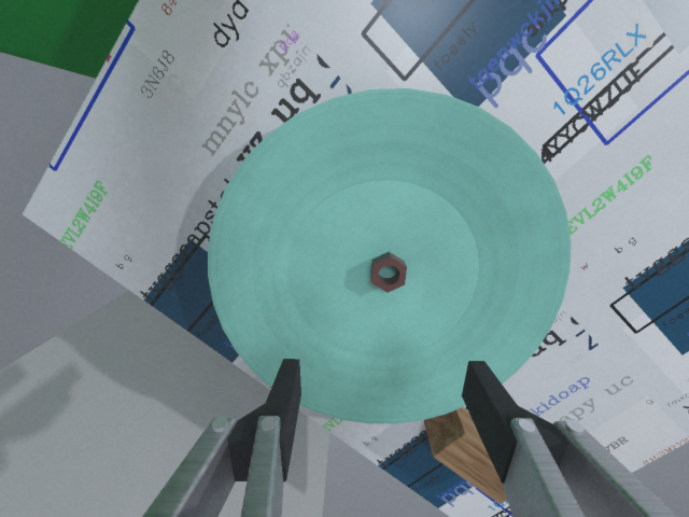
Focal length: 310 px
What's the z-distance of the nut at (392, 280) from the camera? 9.5in
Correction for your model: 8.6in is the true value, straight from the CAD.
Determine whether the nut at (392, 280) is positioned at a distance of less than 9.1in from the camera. yes
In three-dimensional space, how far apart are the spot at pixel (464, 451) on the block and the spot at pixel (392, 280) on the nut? 5.8in
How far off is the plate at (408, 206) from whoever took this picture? 8.1in
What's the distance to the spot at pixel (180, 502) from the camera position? 2.7in
